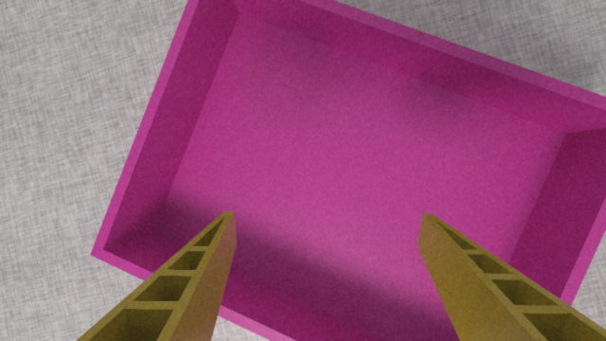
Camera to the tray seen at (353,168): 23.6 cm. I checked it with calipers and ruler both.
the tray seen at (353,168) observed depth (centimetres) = 23.6
